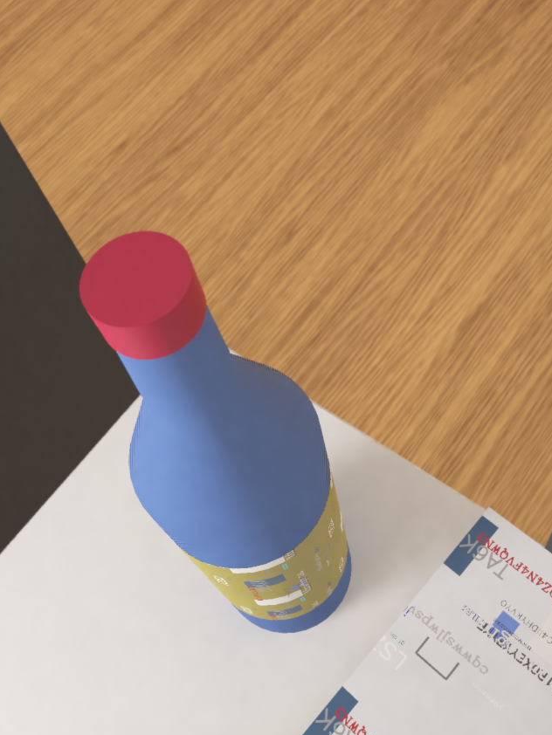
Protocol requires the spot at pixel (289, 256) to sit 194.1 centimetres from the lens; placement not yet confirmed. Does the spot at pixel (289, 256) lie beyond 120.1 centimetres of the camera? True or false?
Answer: true
